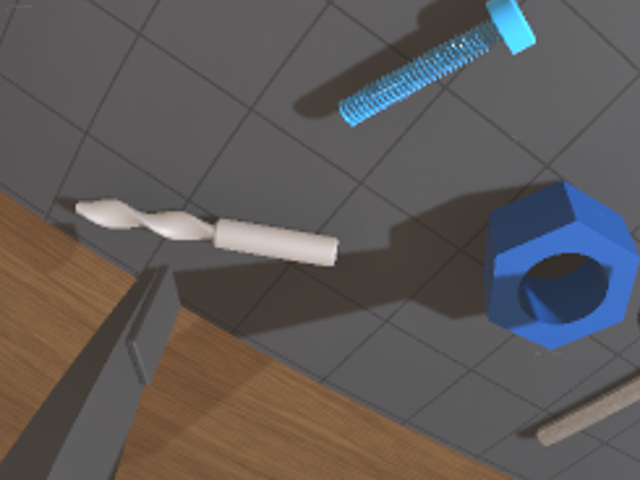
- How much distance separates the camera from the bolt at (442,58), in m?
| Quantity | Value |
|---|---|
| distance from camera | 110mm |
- 0.11 metres
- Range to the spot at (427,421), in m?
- 0.176 metres
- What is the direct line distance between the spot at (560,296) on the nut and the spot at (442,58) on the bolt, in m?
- 0.061 metres
